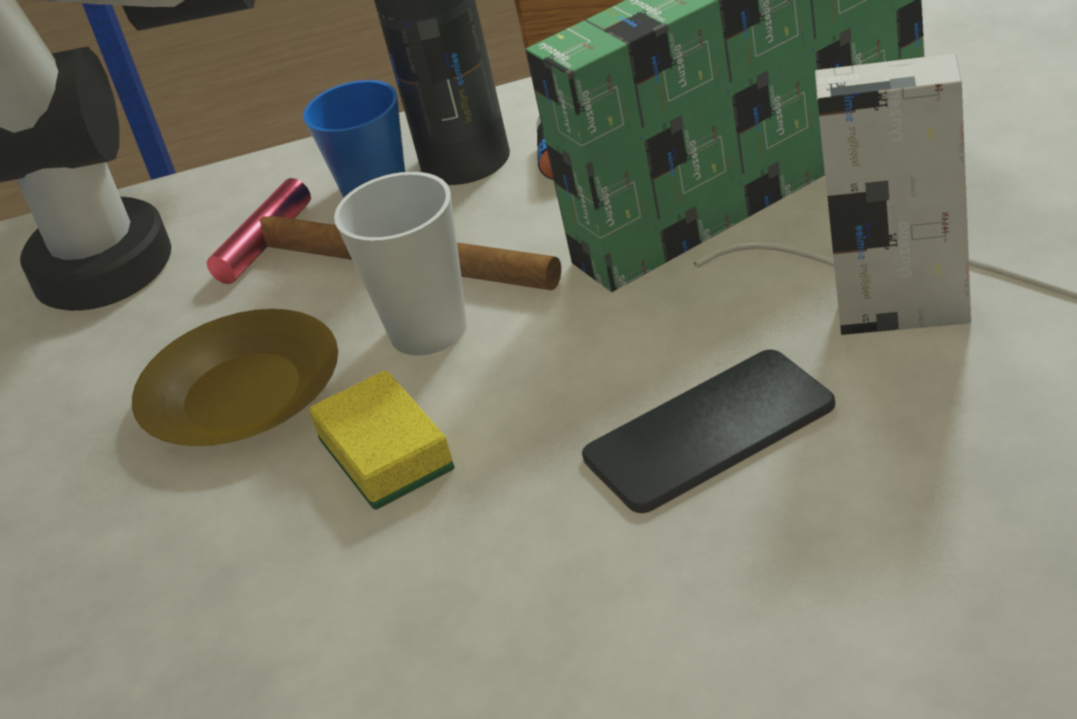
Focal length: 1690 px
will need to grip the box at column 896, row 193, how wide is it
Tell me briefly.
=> Approximately 84 millimetres.
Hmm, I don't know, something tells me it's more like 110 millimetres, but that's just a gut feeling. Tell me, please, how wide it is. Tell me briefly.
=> Maybe 84 millimetres.
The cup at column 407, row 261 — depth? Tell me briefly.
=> 1139 millimetres, roughly.
